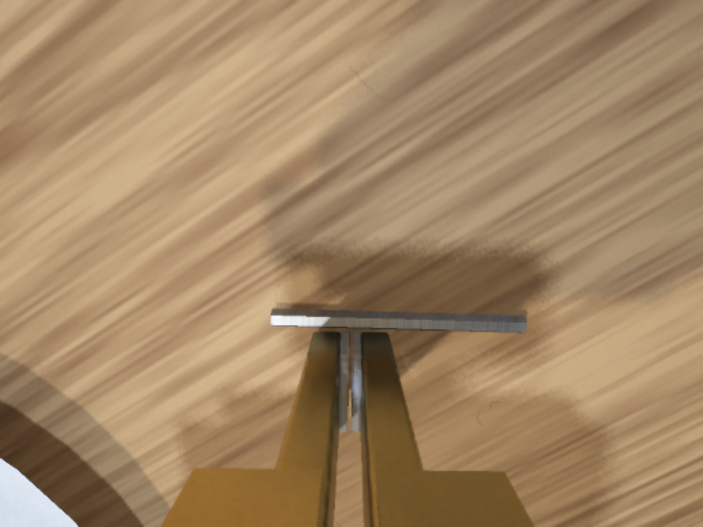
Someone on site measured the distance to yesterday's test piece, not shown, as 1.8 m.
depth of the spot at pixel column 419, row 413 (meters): 0.12
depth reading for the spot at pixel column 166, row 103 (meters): 0.102
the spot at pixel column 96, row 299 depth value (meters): 0.114
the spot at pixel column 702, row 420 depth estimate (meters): 0.12
